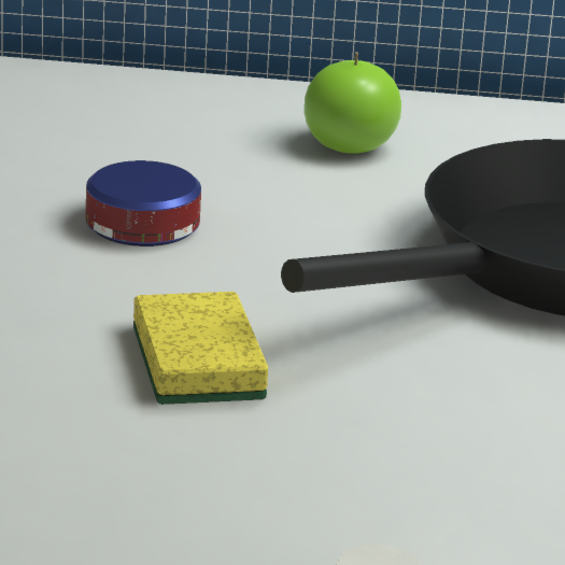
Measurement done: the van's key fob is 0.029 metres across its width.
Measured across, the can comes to 0.08 metres.
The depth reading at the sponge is 1.38 metres.
